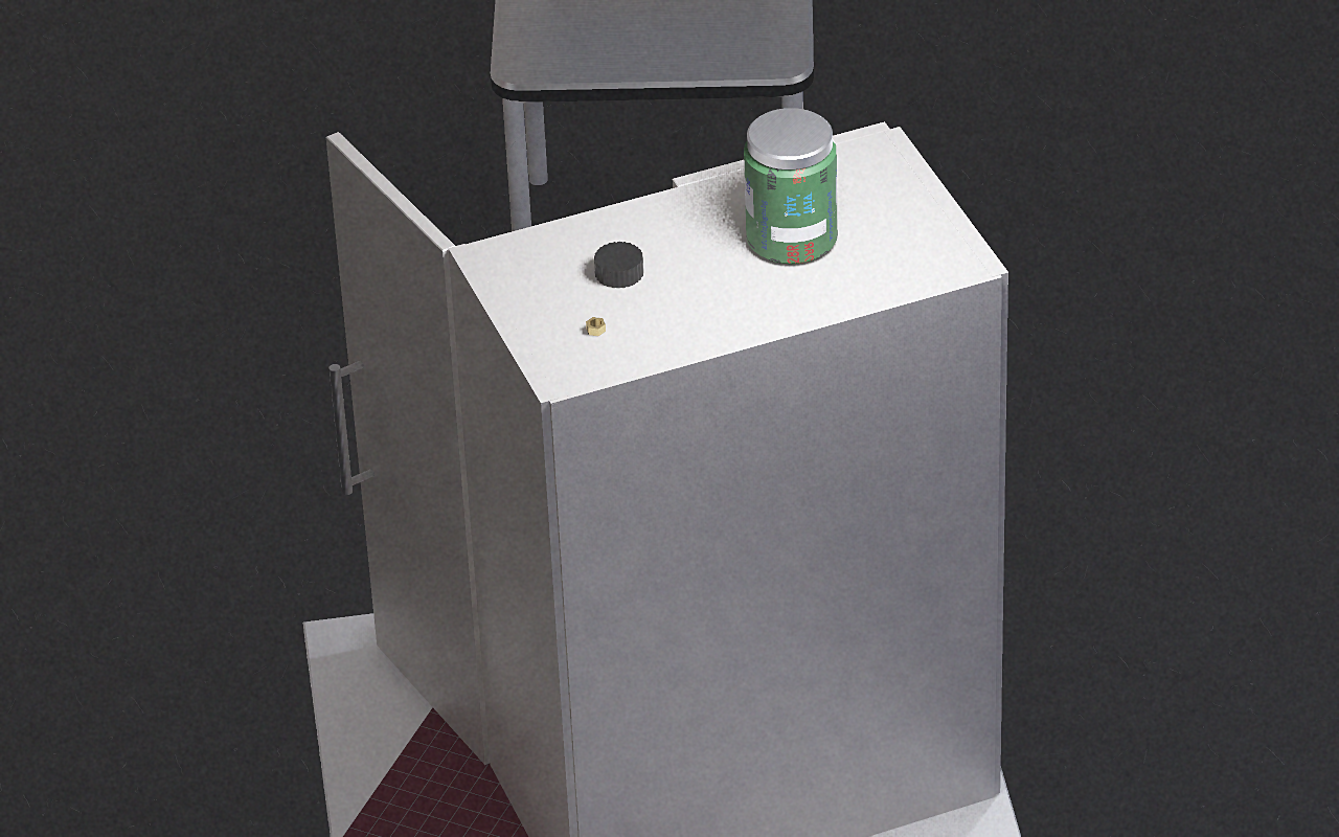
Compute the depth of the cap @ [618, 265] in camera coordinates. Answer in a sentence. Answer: Relative to the camera, the cap @ [618, 265] sits at a depth of 4.28 m.
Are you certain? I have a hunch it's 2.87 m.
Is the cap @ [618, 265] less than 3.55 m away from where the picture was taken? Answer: No
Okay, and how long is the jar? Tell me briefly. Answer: Along its longest axis, the jar measures 0.14 m.
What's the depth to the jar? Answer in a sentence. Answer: Seen from the camera, the jar lies at a depth of 4.24 m.
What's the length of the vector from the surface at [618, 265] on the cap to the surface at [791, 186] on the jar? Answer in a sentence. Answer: The segment joining the surface at [618, 265] on the cap and the surface at [791, 186] on the jar has a length of 0.18 m.
